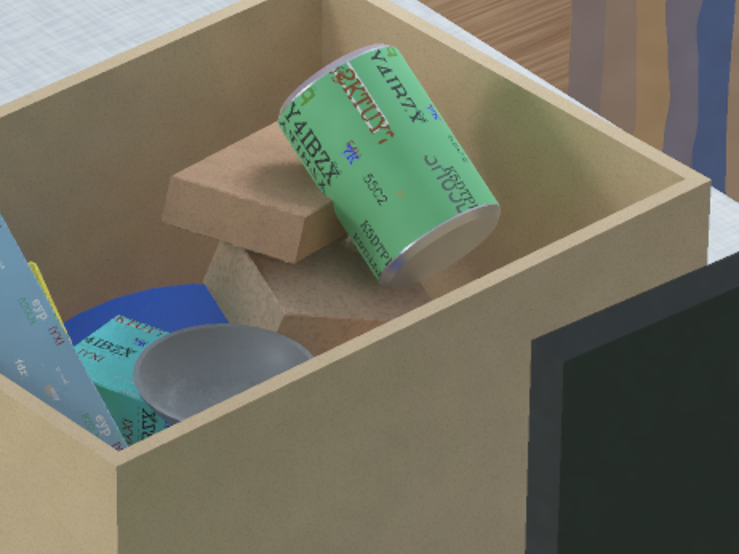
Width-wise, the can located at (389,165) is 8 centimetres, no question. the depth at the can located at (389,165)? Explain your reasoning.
Real span = 8.0 cm (given)
Endpoints: (332, 201), (447, 127)
Span in the image = √((447 - 332)² + (201 - 127)²) = 137 px
Focal length ≈ 6170 px
Depth = focal length × real span / span in the image = 6170 × 8.0 / 137 = 360.3 cm
